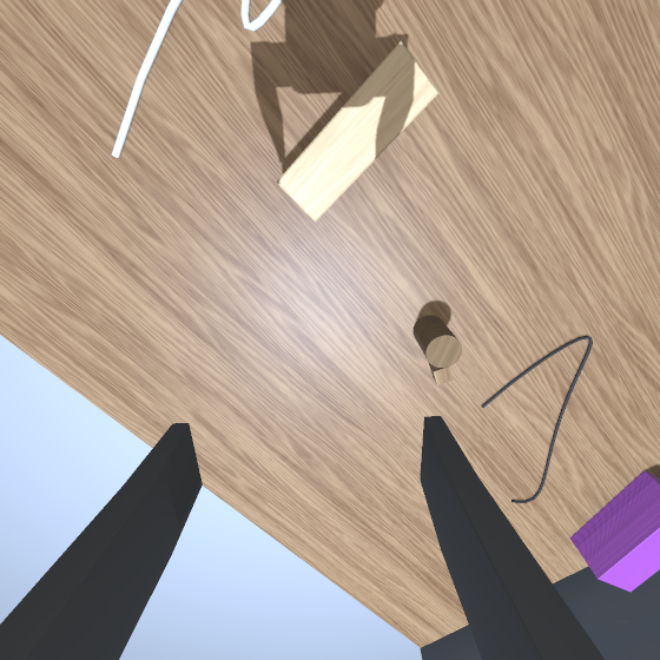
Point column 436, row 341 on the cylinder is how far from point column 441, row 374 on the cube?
7 centimeters
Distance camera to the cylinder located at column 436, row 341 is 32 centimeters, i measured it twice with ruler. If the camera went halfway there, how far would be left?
16 centimeters
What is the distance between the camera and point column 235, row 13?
27 centimeters
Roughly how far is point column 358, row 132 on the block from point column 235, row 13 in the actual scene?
13 centimeters
